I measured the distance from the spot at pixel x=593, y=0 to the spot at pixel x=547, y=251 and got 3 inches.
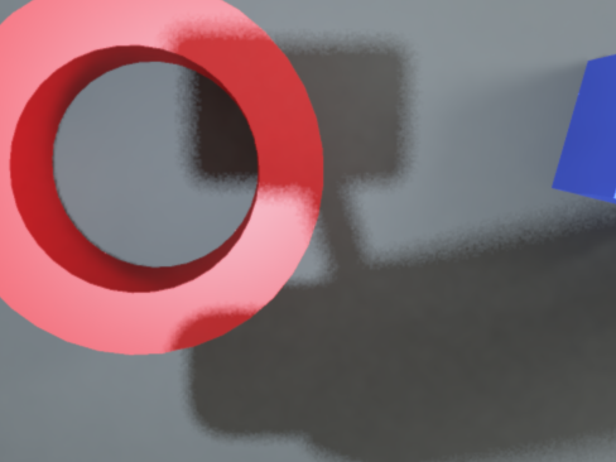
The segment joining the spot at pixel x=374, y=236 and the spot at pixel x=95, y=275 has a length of 3.3 inches.
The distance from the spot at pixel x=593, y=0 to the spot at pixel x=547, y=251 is 3 inches.
